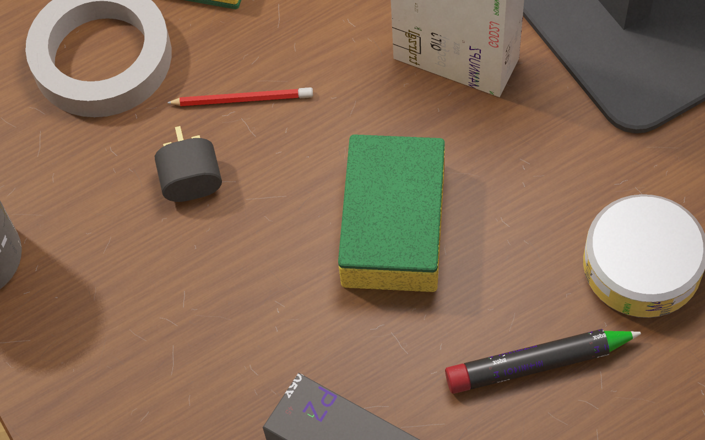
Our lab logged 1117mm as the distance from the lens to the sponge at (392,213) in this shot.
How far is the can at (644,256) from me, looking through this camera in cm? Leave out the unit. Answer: 109.6
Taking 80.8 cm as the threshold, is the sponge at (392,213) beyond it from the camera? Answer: yes
